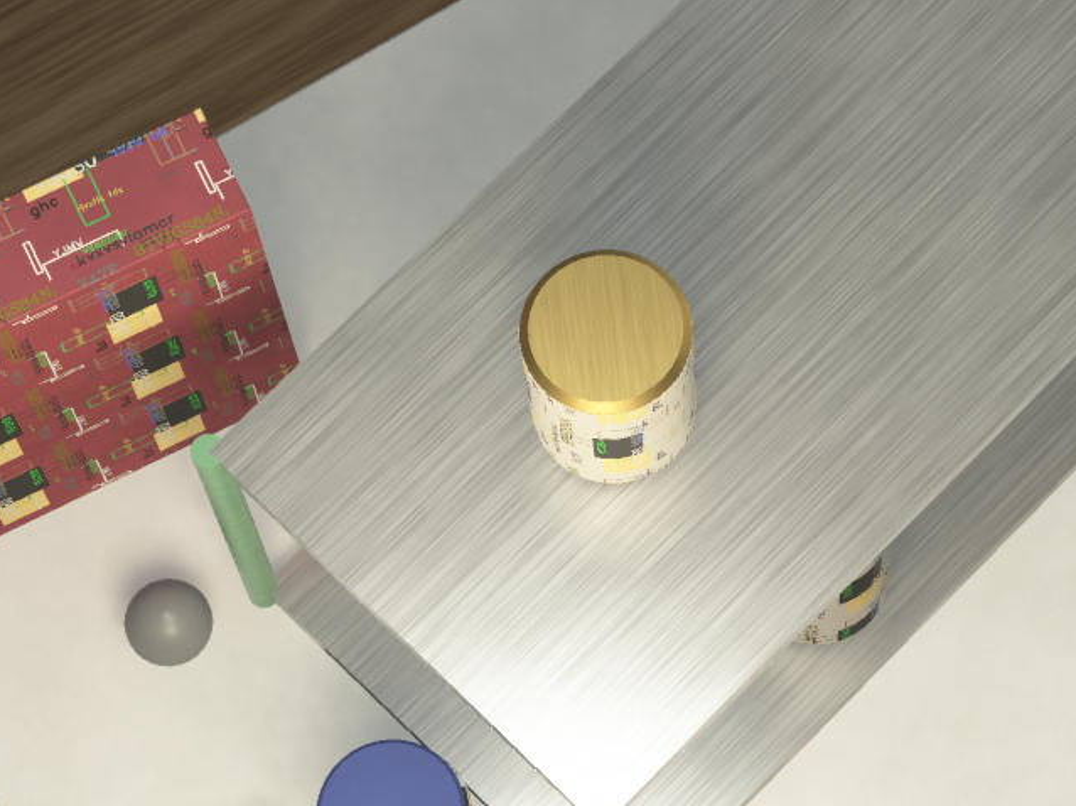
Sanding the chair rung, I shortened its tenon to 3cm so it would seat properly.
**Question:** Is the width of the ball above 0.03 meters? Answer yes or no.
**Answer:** yes

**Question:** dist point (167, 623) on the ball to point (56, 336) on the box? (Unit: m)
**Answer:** Around 0.2 meters.

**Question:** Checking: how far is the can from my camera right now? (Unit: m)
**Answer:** The can sits about 1.95 meters away.

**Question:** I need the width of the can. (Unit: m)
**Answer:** Close to 0.07 meters.

